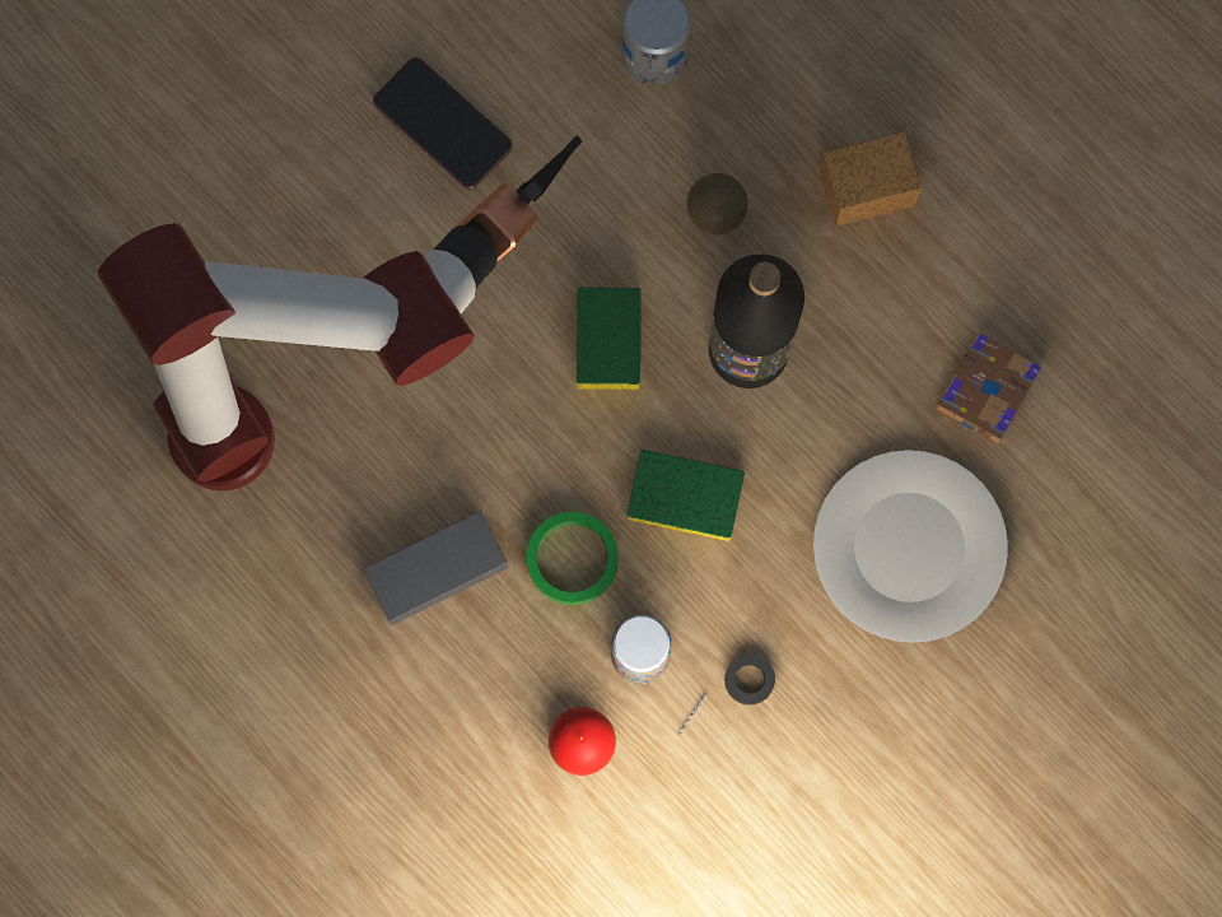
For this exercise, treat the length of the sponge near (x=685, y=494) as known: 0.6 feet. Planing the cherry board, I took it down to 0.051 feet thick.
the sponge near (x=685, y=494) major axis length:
0.6 feet
